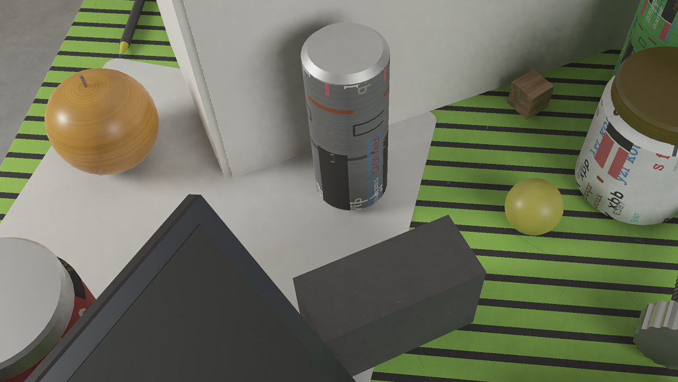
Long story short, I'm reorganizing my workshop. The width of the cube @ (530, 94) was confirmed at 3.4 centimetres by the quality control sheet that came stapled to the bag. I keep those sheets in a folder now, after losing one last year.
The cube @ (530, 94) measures 3.4 centimetres across.
